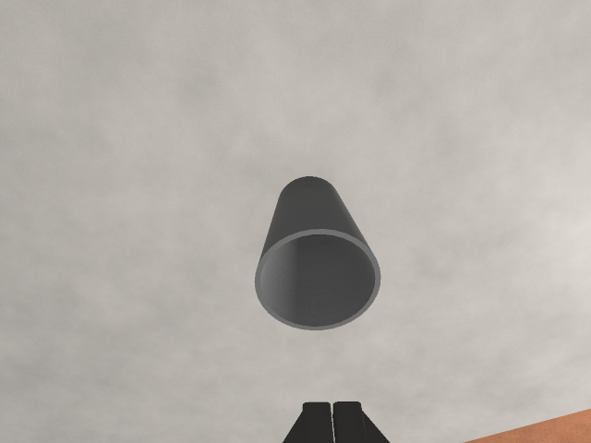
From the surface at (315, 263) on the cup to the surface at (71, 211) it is 0.187 meters.
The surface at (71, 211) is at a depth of 0.286 meters.
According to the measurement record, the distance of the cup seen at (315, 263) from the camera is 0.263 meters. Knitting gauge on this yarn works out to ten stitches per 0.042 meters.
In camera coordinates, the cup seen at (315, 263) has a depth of 0.263 meters.
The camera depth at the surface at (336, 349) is 0.36 meters.
